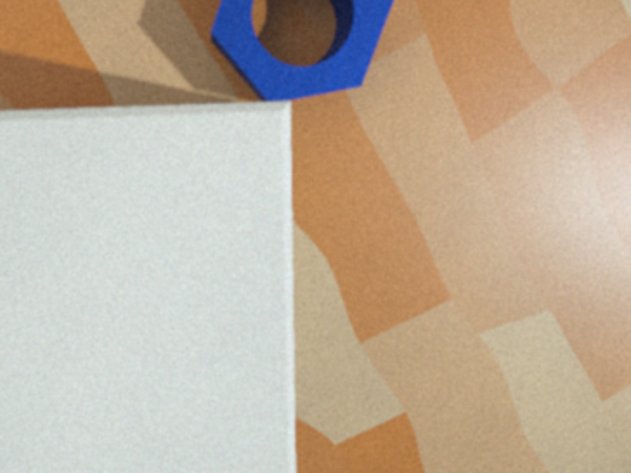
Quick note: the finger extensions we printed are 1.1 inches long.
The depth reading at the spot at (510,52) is 6 inches.
